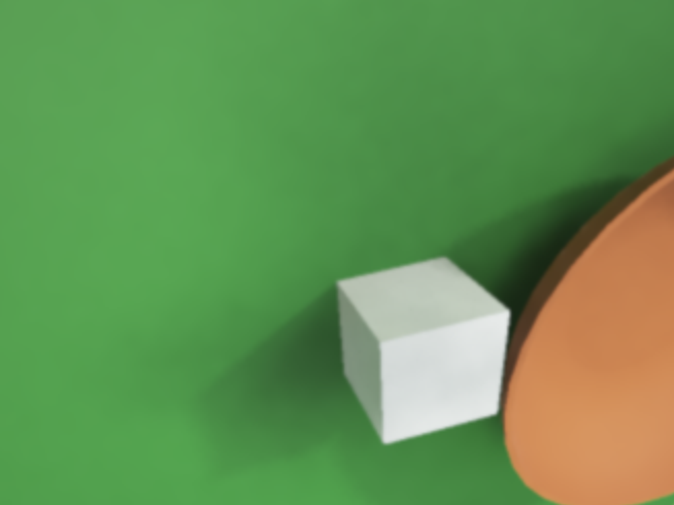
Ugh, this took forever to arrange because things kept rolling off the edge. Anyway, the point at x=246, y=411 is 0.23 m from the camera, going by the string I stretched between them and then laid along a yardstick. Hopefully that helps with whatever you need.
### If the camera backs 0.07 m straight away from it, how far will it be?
It works out to 0.3 m.

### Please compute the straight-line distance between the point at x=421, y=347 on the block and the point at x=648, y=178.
It comes to 0.094 m.

